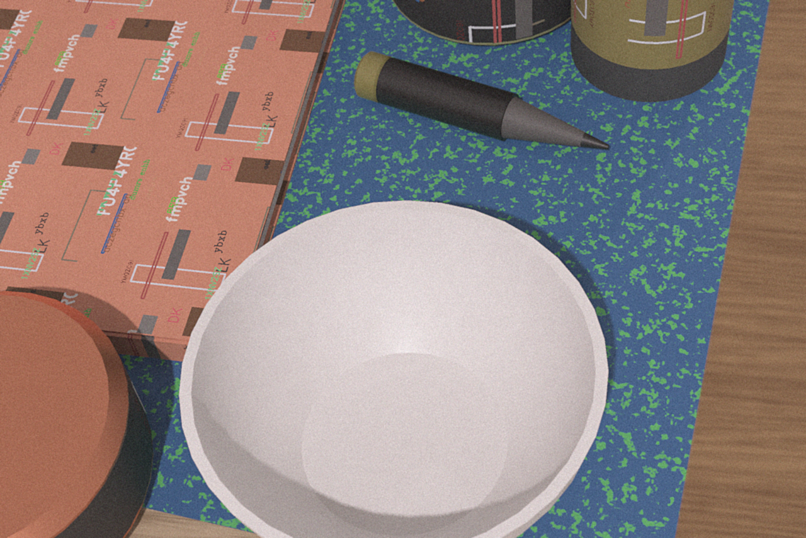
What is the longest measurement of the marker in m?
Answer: 0.085
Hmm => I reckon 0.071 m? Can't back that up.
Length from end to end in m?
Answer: 0.085
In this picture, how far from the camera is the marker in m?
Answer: 0.418
